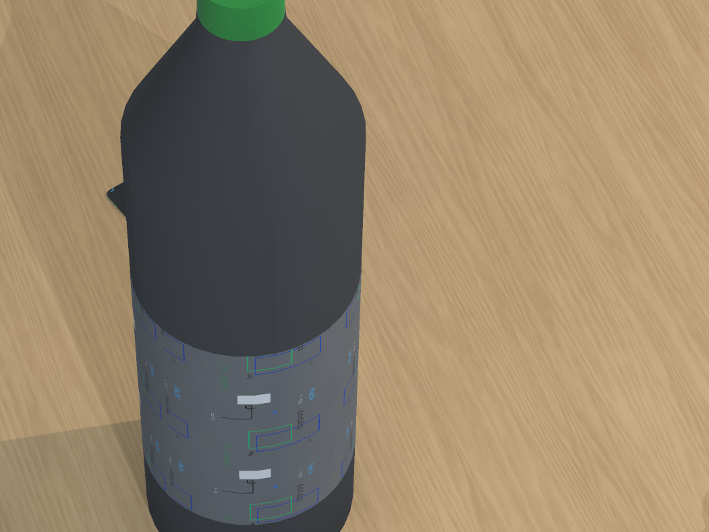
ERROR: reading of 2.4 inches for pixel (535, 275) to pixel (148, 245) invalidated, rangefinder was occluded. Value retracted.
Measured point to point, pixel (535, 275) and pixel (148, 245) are 11.6 inches apart.
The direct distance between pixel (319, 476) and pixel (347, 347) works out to 2.8 inches.
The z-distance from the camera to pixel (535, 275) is 48.2 inches.
